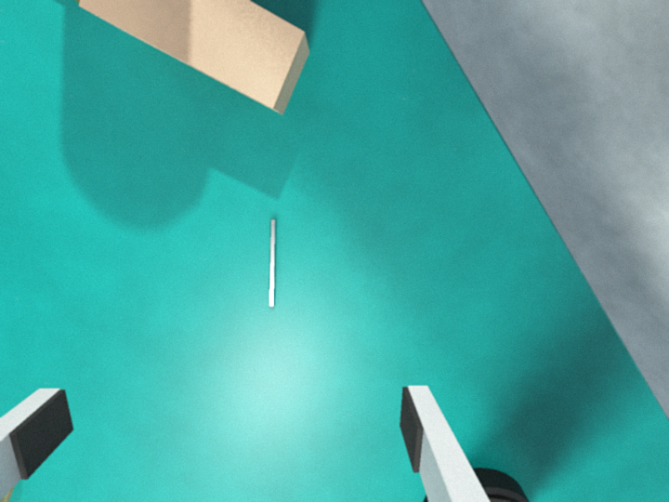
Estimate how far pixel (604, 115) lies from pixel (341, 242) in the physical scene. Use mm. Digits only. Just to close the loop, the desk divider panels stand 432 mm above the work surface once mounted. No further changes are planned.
341
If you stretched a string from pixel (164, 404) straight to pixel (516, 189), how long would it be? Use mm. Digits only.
298
